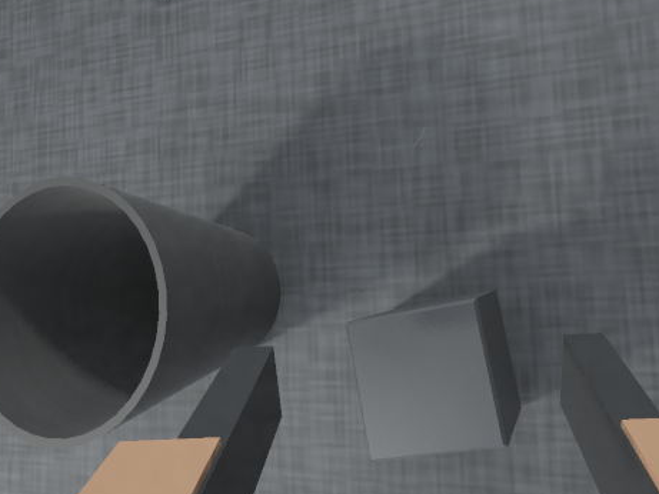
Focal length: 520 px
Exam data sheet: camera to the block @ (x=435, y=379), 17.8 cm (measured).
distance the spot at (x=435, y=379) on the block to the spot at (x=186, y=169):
17.9 cm
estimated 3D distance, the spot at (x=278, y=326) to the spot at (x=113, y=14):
20.2 cm
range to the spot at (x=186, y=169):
29 cm
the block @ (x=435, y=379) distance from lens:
17.8 cm
